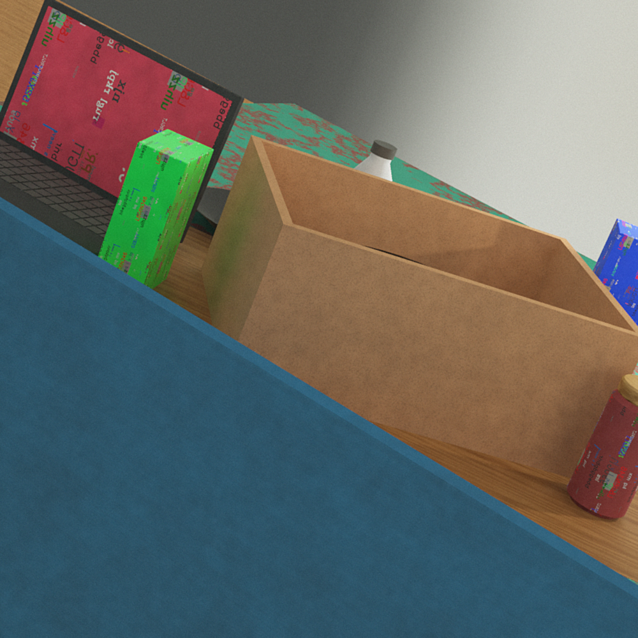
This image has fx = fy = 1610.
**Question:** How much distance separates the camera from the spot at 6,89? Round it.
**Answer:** 19 ft, roughly.

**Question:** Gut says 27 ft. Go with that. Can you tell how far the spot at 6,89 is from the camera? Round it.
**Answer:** Estimated at 19 ft.

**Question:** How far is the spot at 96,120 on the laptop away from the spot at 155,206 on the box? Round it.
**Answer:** I'd say 1 ft.

